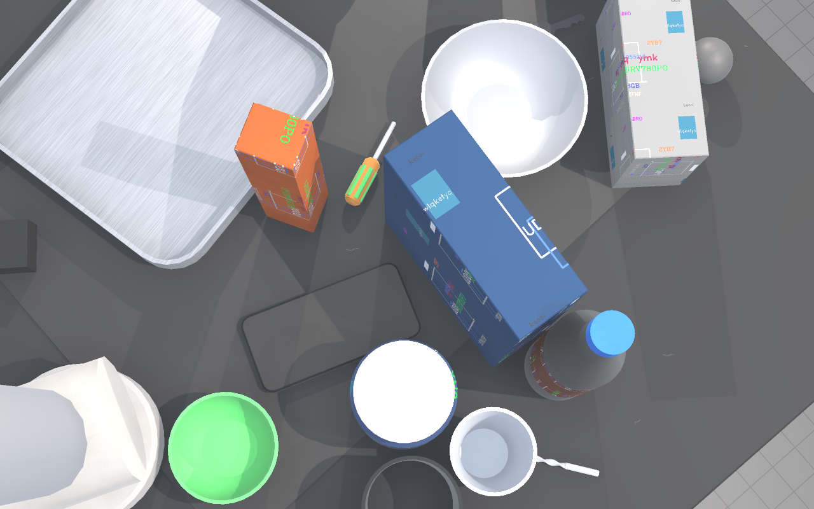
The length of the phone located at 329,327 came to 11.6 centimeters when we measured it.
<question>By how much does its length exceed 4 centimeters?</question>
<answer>7.6 centimeters</answer>
